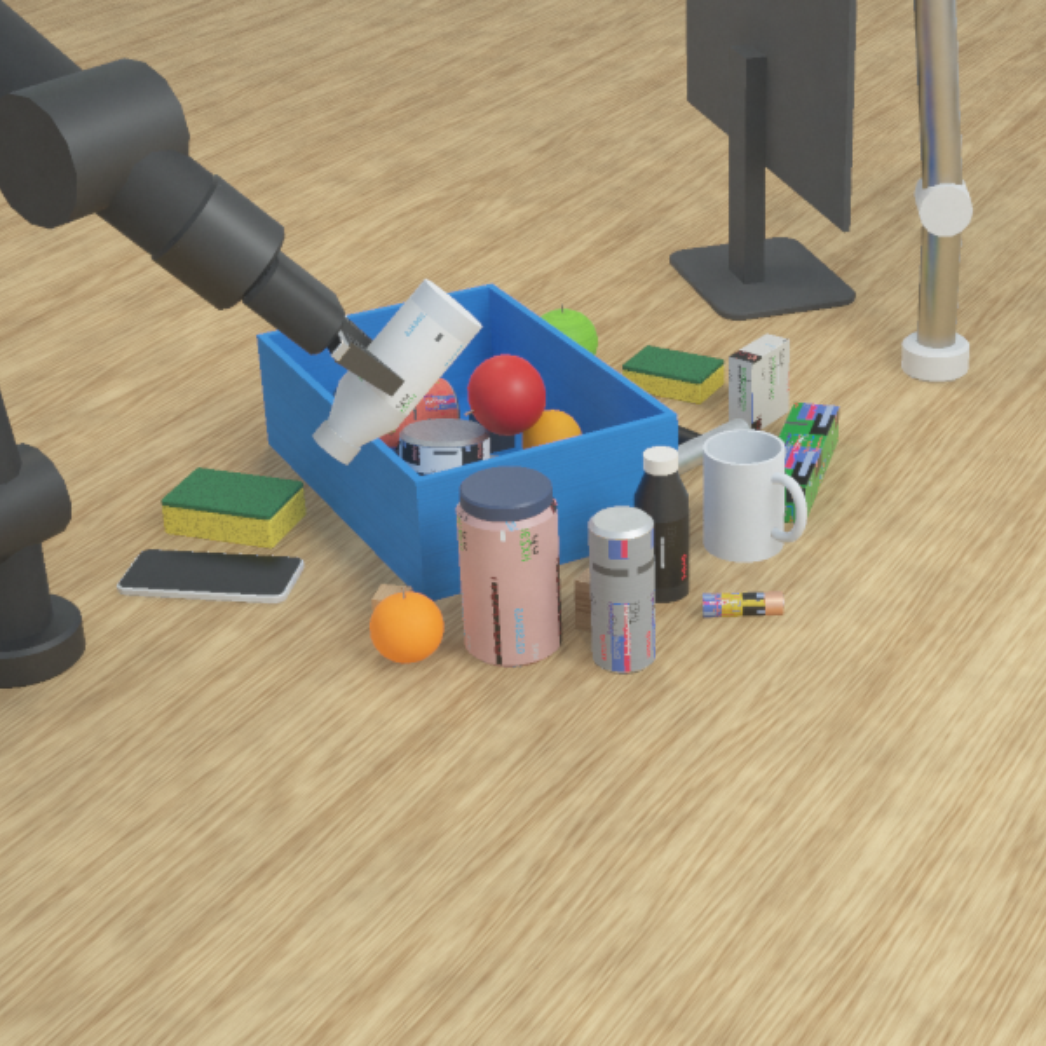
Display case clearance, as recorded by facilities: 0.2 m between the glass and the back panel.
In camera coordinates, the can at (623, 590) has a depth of 1.73 m.
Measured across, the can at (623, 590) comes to 0.05 m.
